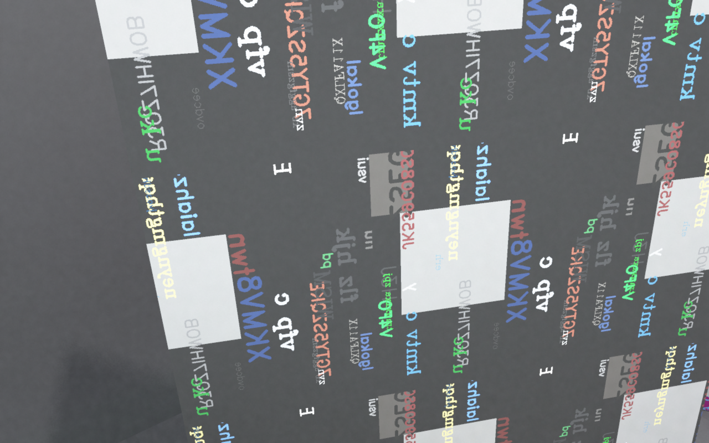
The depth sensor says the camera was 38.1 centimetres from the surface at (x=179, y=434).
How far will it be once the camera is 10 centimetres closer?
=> 28.1 centimetres
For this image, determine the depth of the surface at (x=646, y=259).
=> about 23.7 centimetres
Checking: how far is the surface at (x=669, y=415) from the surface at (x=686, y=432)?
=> about 1.6 centimetres
